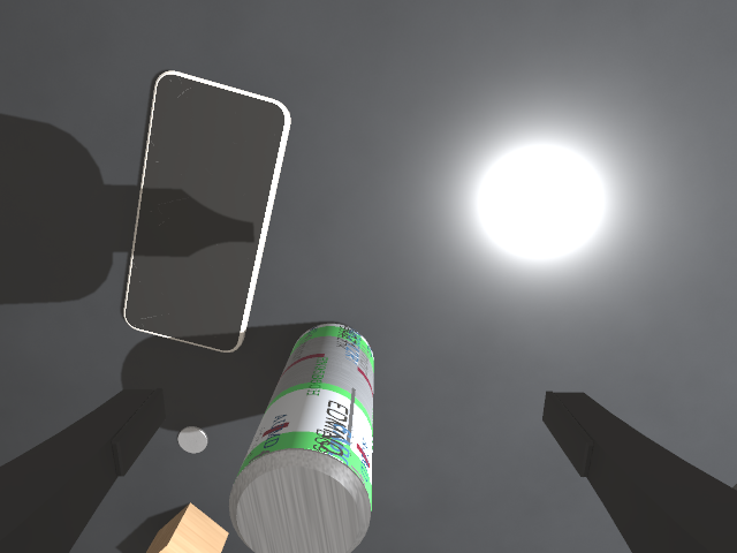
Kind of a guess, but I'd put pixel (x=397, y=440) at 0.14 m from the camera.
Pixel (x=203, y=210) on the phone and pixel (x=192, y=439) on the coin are 0.159 m apart.
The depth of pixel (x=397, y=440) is 0.308 m.
